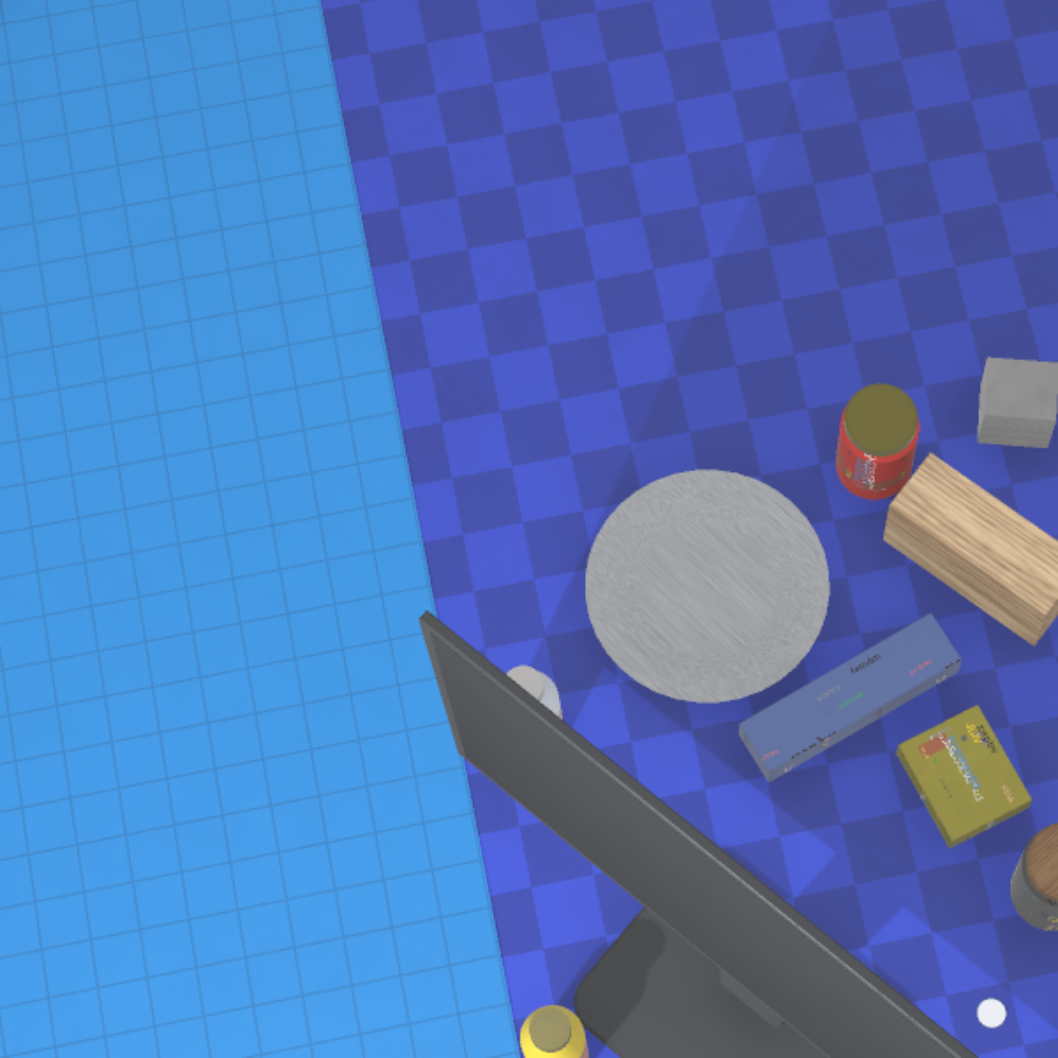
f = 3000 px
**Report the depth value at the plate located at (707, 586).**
~2.4 m.

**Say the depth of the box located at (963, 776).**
~2.3 m.

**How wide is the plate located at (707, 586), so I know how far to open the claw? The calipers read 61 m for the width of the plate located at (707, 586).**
Roughly 0.2 m. The 61 m figure must have the wrong number or unit.

